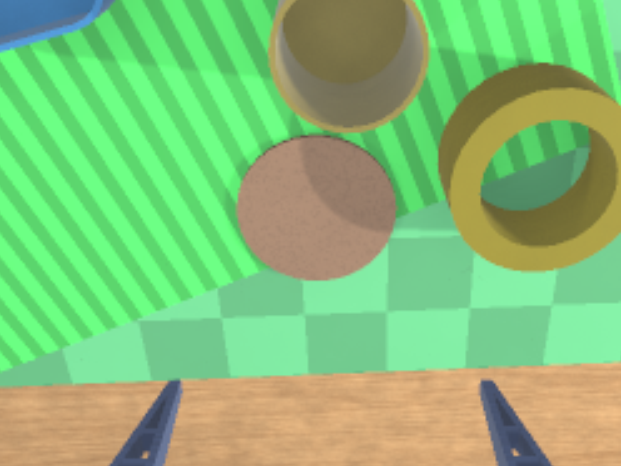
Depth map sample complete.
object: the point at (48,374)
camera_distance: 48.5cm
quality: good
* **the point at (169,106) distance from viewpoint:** 39.6cm
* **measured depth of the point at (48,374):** 48.5cm
